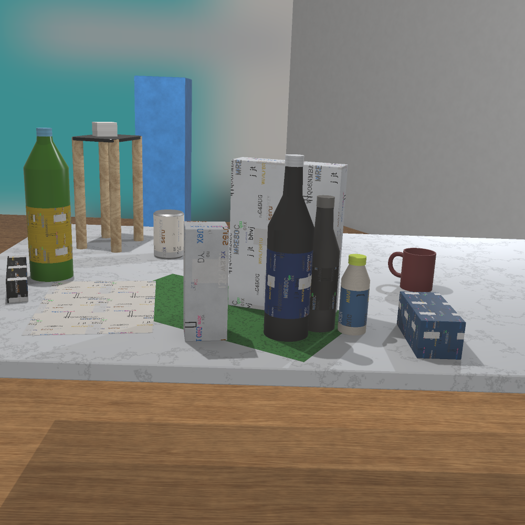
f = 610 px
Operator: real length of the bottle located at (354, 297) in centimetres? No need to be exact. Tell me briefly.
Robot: 14 cm end to end.
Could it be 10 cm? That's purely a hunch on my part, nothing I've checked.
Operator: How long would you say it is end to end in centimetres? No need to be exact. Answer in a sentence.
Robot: My estimate is 14 cm.
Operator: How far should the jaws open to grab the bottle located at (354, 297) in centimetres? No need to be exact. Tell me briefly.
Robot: About 5 cm.
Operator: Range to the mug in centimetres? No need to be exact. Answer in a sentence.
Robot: The camera is 129 cm from the mug.
